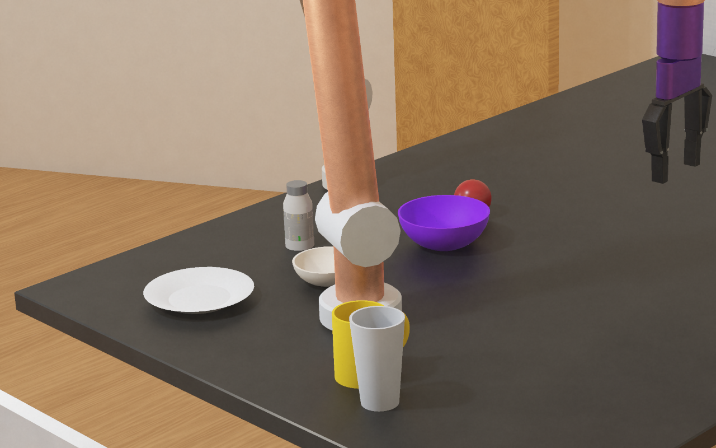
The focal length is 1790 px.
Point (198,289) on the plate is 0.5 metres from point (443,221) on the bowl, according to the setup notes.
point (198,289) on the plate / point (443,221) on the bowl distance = 0.5 metres
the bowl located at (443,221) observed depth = 3.3 metres
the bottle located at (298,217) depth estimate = 3.2 metres
